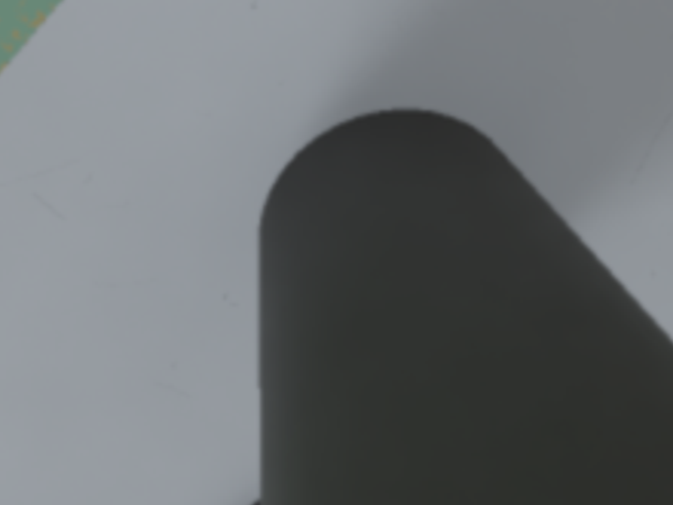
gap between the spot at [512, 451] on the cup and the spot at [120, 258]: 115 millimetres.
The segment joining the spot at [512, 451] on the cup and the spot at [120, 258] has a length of 115 millimetres.
